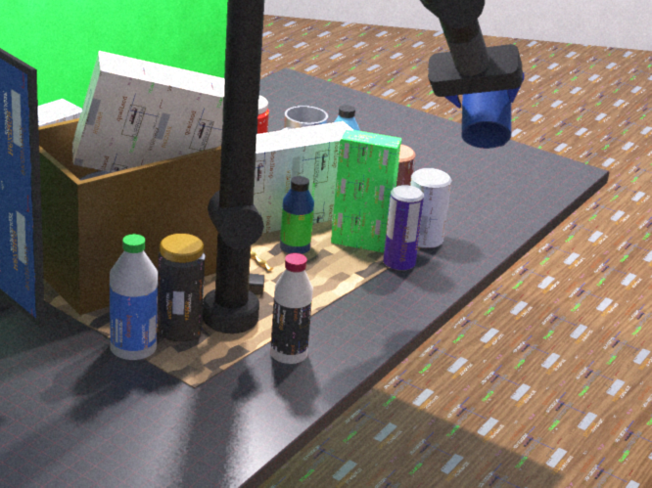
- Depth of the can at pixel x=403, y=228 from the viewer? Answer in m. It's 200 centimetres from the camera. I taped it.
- 2 m.
